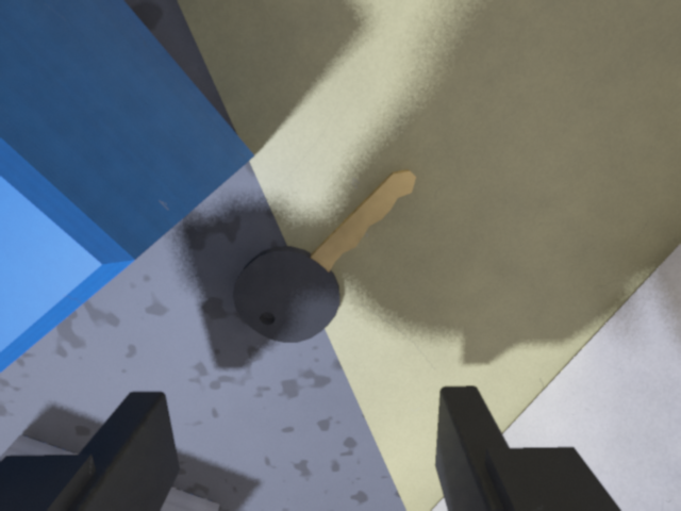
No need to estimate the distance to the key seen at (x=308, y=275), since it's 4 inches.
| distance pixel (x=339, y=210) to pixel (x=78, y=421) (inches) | 5 |
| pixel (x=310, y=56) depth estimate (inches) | 3 |
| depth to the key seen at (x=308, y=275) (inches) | 4 |
